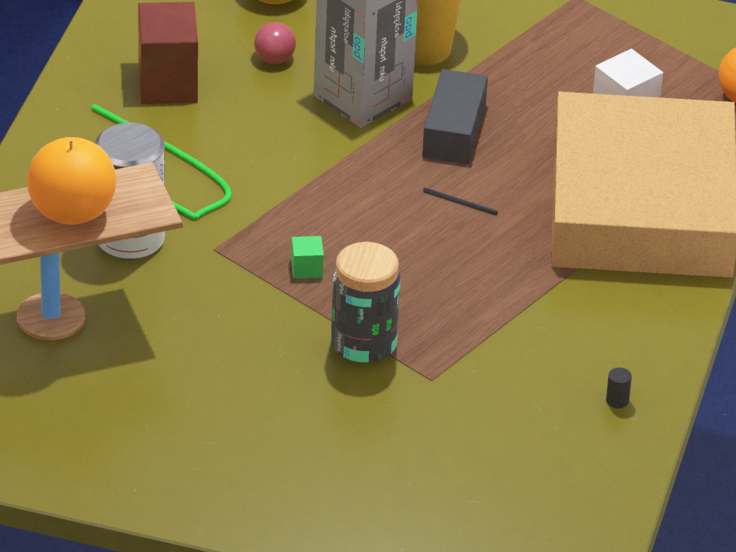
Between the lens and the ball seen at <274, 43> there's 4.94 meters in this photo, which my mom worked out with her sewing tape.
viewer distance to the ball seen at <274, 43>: 4.94 meters
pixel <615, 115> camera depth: 4.81 meters
